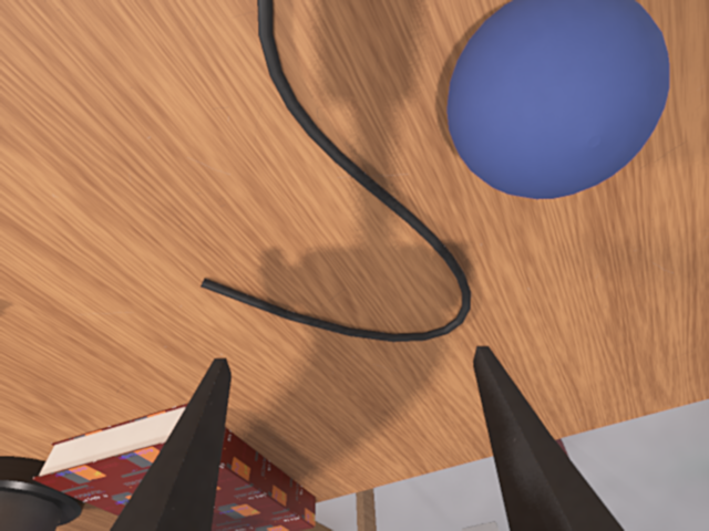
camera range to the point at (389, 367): 25cm
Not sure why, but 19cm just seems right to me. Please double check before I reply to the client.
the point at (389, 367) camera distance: 25cm
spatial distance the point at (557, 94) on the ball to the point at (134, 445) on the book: 29cm
